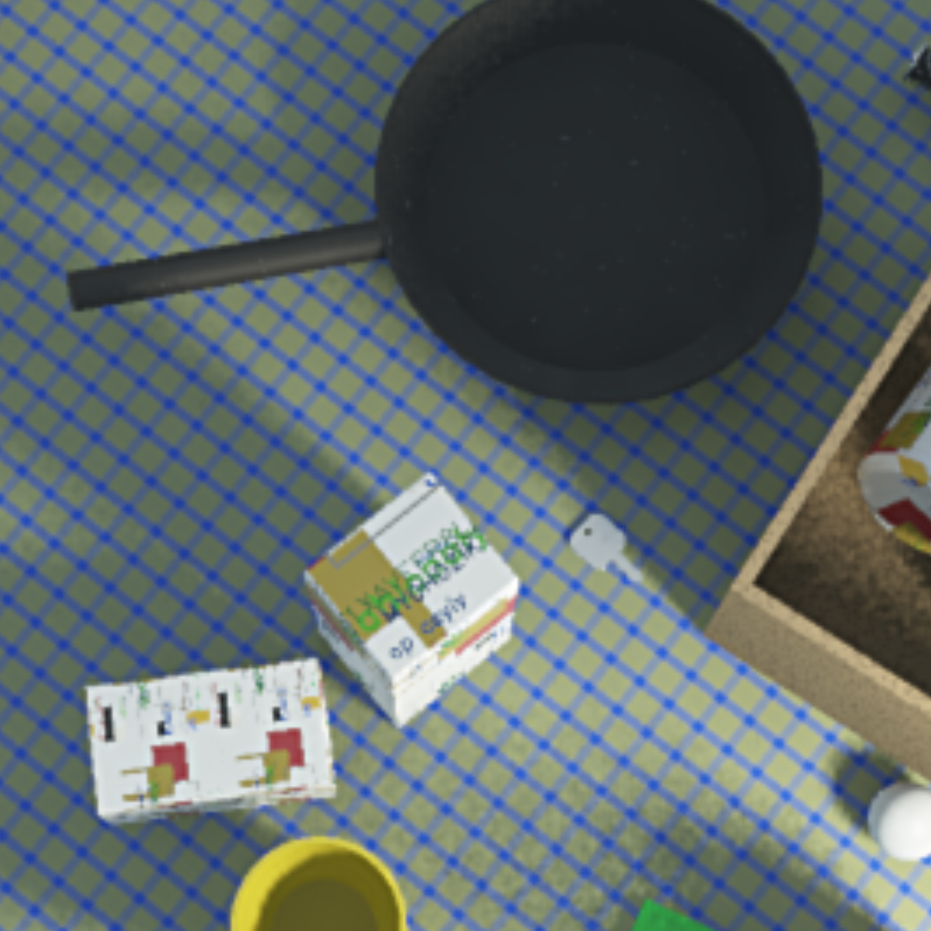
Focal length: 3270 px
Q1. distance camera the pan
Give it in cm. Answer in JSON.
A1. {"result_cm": 179}

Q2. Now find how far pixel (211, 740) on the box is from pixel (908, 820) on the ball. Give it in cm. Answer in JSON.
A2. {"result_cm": 36}

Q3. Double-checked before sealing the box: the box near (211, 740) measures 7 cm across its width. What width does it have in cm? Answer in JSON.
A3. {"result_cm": 7}

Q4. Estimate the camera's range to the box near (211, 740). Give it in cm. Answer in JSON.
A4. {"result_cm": 164}

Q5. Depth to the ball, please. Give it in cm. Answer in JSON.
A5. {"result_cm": 167}

